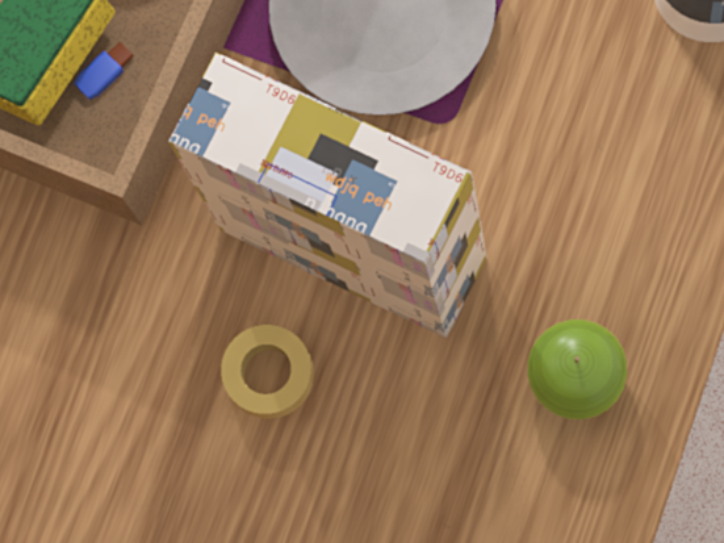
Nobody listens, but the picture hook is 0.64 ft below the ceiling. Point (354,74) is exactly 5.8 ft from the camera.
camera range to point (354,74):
5.8 ft
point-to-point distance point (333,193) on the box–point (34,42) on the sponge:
1 ft
